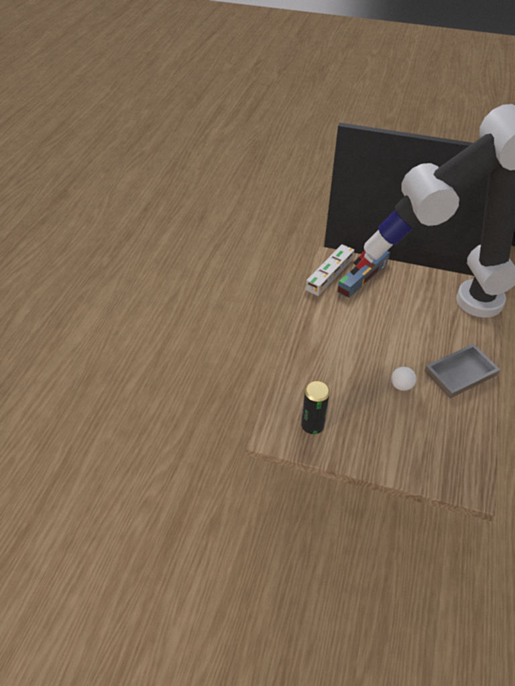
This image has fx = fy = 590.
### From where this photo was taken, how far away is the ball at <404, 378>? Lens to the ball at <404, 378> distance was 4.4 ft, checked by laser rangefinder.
4.4 ft

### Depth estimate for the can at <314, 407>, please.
About 4 ft

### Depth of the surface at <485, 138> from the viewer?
About 3.9 ft

